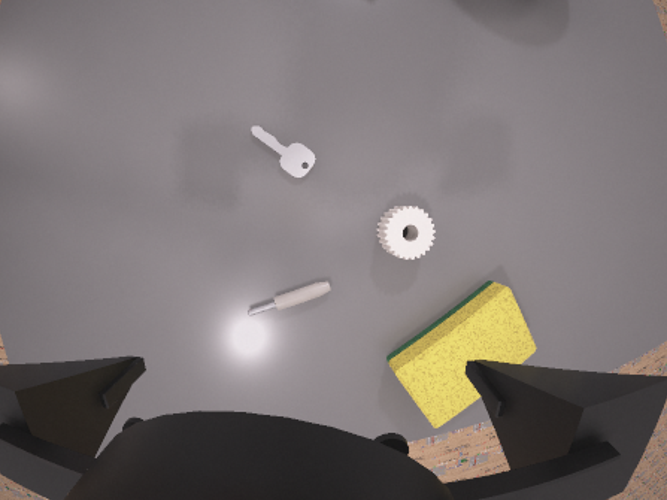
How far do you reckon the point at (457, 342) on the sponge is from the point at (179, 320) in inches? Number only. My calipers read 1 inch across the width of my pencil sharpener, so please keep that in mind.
6.8
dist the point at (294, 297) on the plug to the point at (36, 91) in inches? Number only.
9.7
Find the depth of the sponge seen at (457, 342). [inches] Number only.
7.8
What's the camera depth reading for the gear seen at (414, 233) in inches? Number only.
7.9
